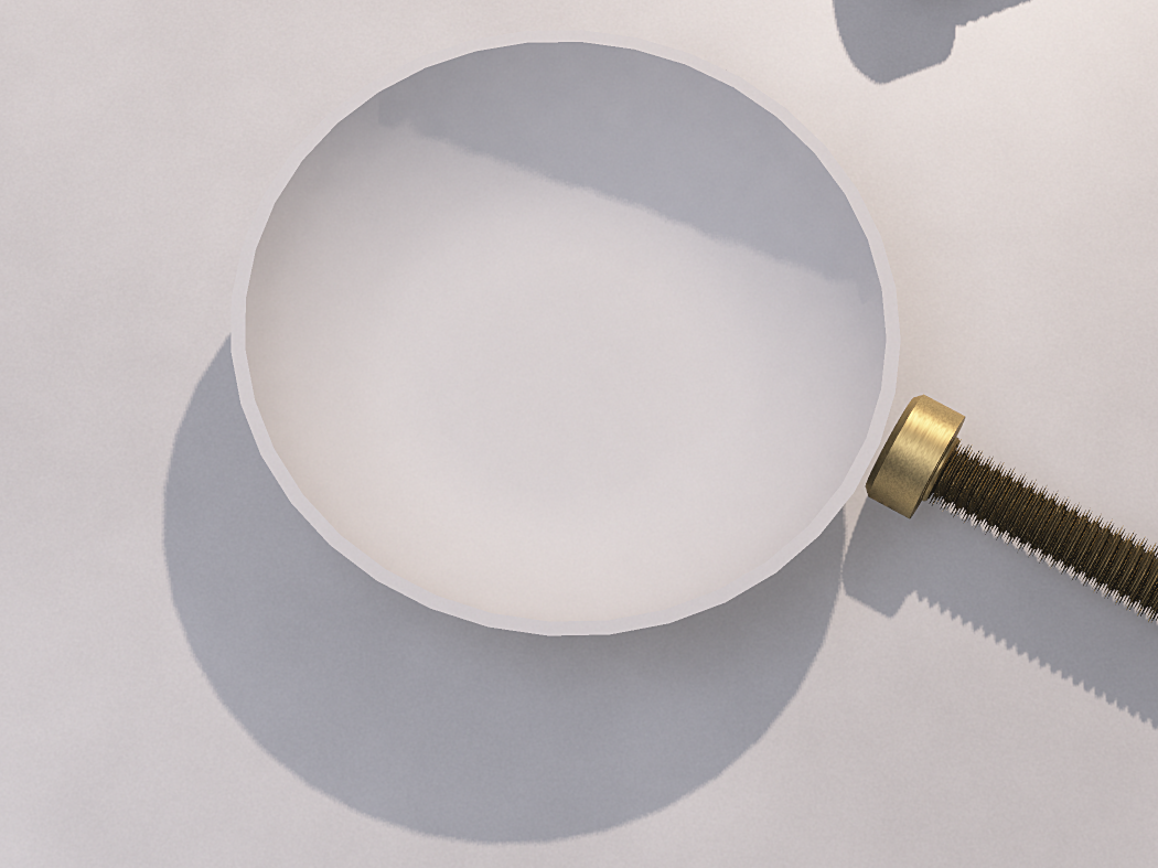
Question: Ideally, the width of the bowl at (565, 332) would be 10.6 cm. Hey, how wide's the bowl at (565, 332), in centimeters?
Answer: 13.9 centimetres

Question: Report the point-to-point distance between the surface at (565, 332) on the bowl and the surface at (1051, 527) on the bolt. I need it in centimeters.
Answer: 11.3 centimetres

